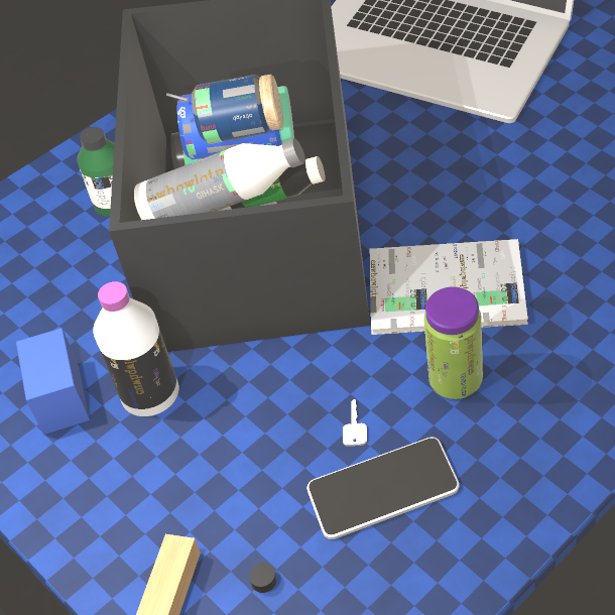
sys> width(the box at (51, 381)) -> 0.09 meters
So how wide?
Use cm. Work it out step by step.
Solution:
Real span = 9.0 cm (as stated)
No estimate is needed, so the answer is 9.0 cm.
